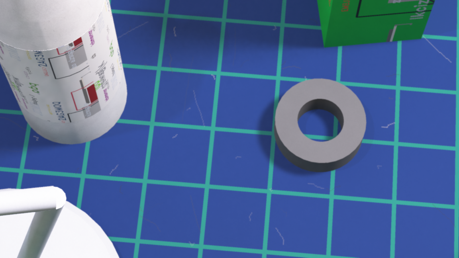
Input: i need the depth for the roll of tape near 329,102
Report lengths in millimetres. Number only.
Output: 775
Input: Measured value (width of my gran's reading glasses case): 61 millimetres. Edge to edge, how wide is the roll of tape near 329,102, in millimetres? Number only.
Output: 62
